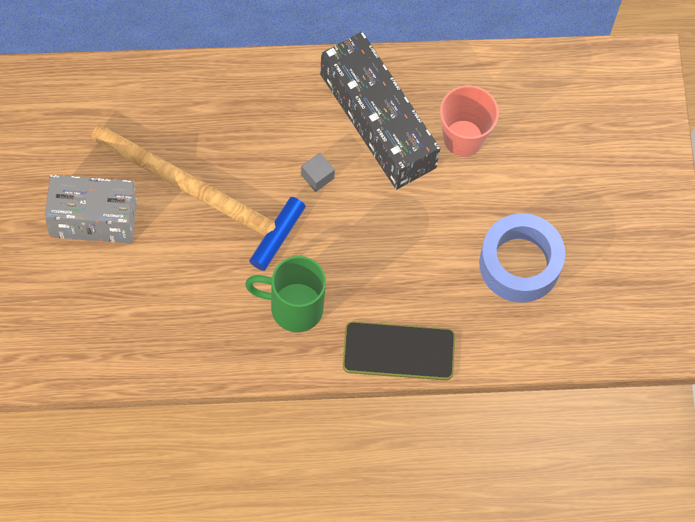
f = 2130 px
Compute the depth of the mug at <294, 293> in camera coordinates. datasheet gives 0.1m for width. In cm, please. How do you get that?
Physical size: about 10.0 cm (given)
Edges: (271, 311), (320, 267)
Size in the image = sqrt((320 - 271)^2 + (311 - 267)^2) = 66 px
Depth = focal length * physical size / size in the image = 2130 * 10.0 / 66 = 322.7 cm
